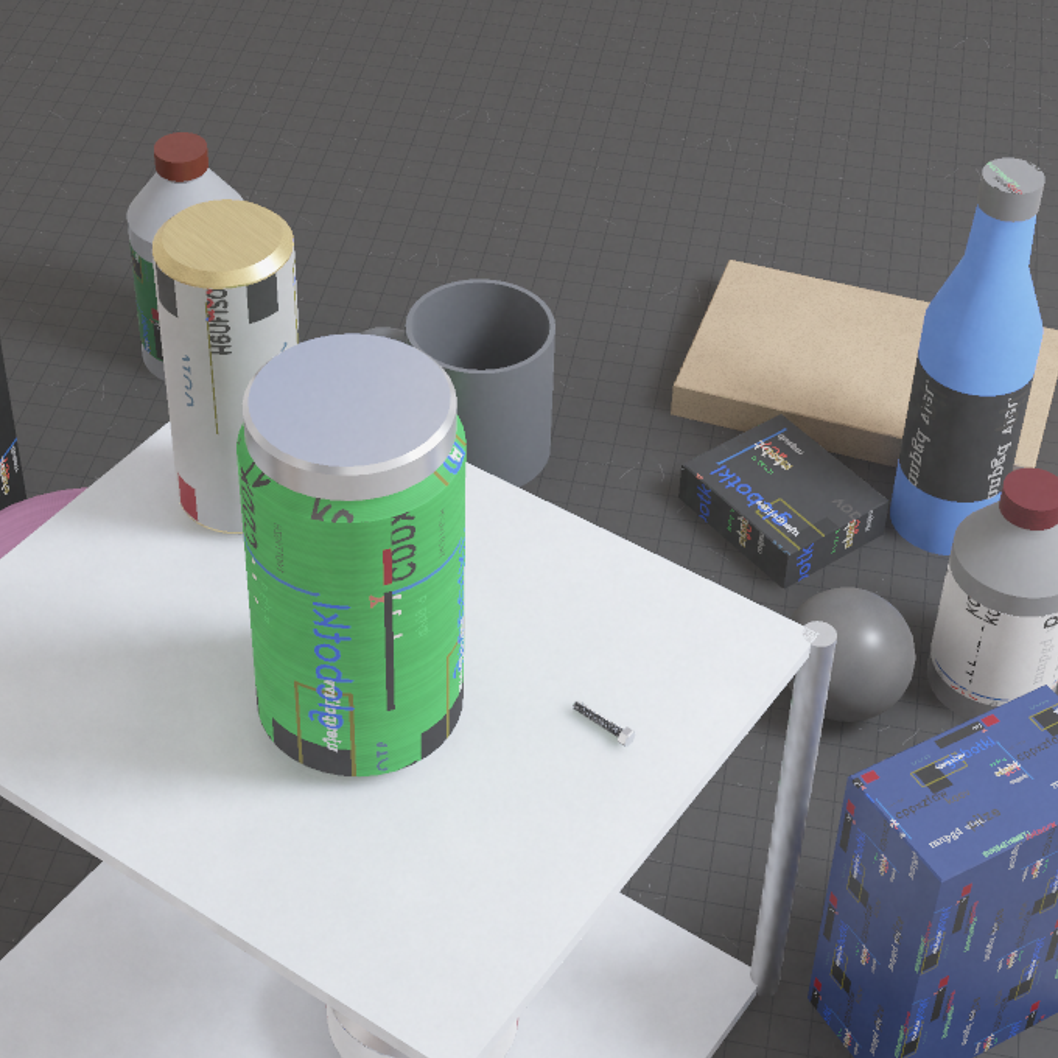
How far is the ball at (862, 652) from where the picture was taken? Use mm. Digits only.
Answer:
1090
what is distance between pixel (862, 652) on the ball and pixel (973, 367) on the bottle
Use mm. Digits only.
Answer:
160
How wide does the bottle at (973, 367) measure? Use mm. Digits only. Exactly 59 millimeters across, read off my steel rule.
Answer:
59
